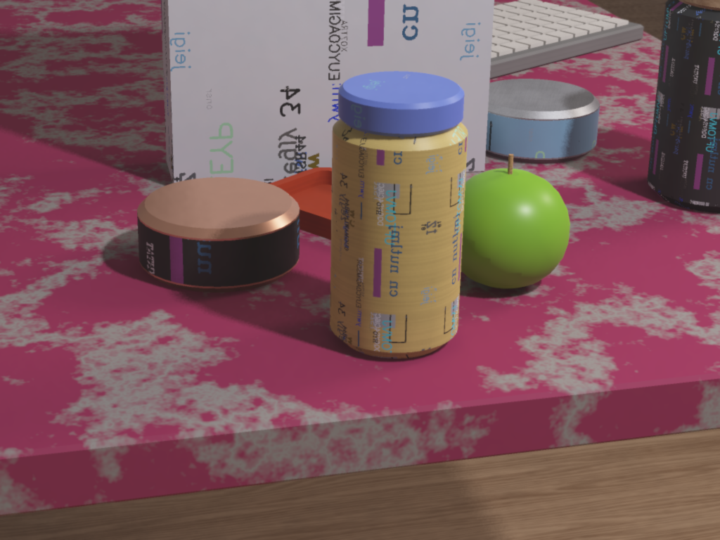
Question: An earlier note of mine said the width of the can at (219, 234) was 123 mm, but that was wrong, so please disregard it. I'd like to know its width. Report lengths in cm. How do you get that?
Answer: Depth ≈ 74.4 cm
Endpoints: (138, 234), (299, 234)
Size in the image = 299 − 138 = 161 px
Focal length ≈ 1440 px
Physical size = depth × size in the image / focal length = 74.4 × 161 / 1440 = 8.3 cm
